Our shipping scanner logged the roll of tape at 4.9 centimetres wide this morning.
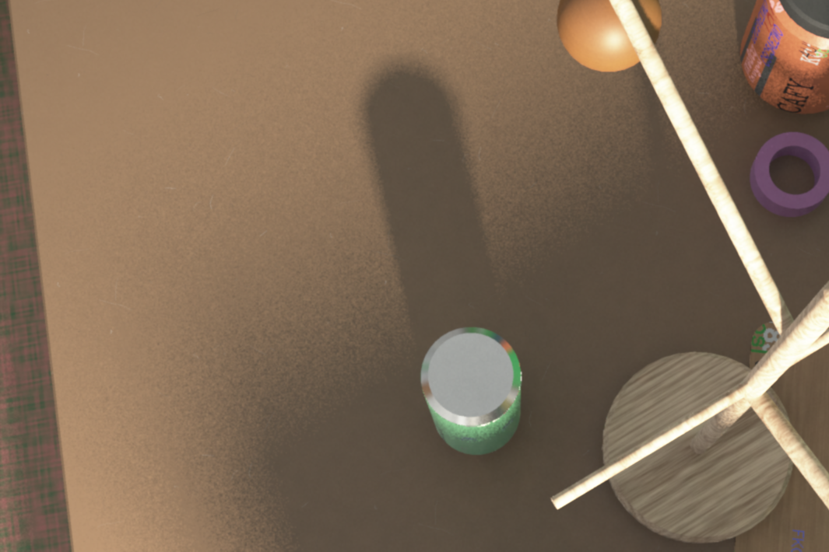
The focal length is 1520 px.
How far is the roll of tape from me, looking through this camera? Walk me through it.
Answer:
Real size ≈ 4.9 cm (your figure)
Opposite edges: (757, 157), (828, 192)
Apparent size = sqrt((828 - 757)^2 + (192 - 157)^2) = 79 px
Distance = focal length * real size / apparent size = 1520 * 4.9 / 79 = 94.3 cm
